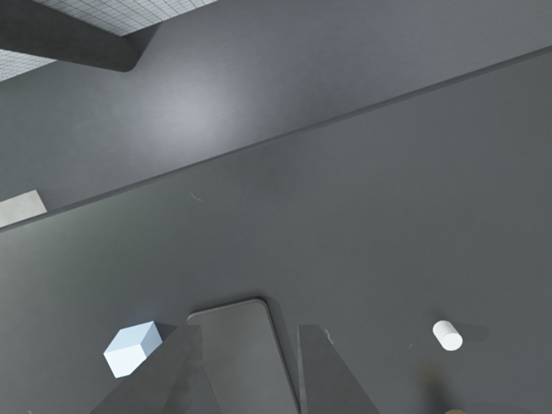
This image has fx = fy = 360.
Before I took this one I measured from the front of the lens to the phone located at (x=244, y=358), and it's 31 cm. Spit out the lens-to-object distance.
31 cm
